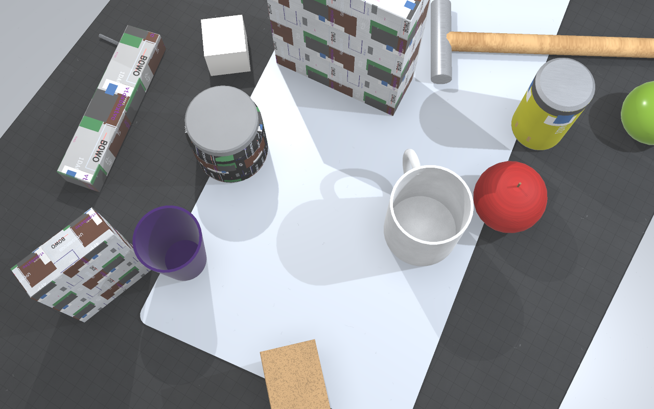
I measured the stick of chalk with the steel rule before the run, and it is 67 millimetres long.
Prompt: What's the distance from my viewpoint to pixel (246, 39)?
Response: Pixel (246, 39) is at a depth of 943 millimetres.

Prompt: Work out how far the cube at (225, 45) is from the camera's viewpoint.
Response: Measured from the camera, the cube at (225, 45) is 900 millimetres away.

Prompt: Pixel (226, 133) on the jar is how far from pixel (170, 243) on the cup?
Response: The Euclidean distance from pixel (170, 243) on the cup to pixel (226, 133) on the jar measures 154 millimetres.

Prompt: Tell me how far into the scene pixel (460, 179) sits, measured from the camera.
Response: The depth of pixel (460, 179) is 788 millimetres.

